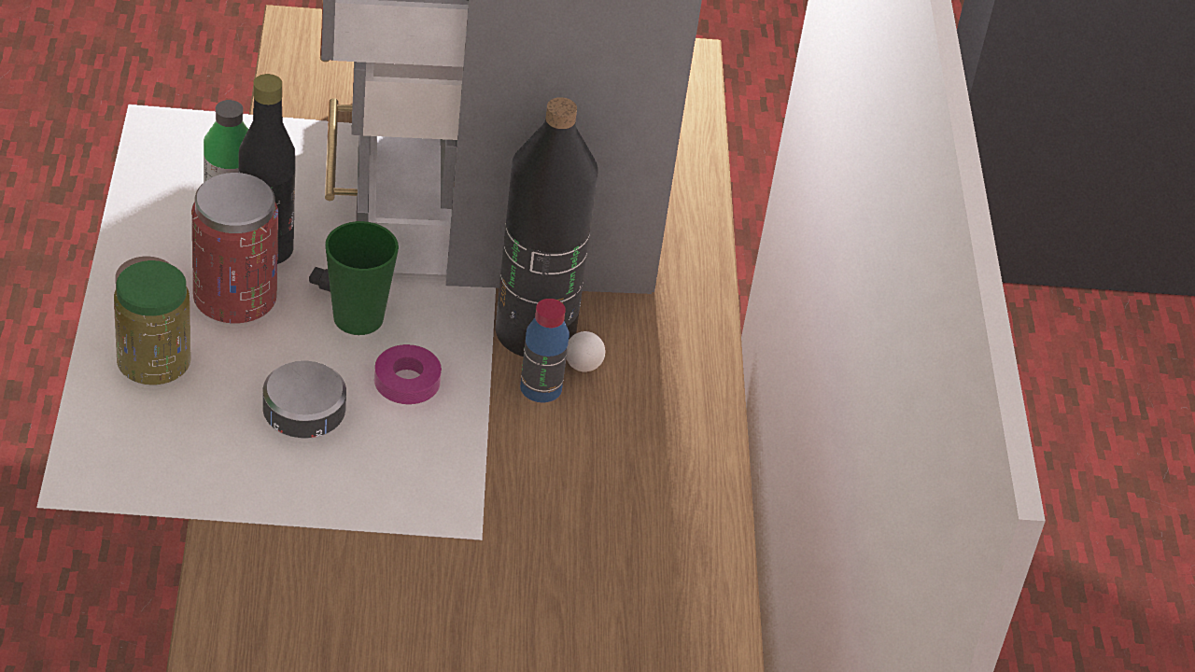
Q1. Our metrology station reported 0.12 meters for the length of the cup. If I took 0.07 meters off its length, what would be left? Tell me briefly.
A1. That comes to 0.05 meters.

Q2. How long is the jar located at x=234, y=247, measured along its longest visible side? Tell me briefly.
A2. The span of the jar located at x=234, y=247 along its longest direction is 0.16 meters.

